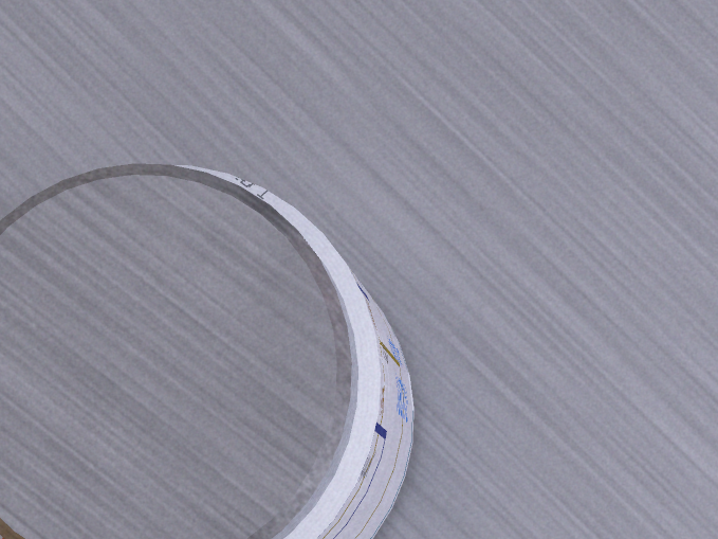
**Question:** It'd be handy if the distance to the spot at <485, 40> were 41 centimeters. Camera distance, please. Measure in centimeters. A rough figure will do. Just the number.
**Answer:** 56

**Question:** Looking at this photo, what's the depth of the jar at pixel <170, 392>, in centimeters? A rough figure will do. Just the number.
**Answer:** 46

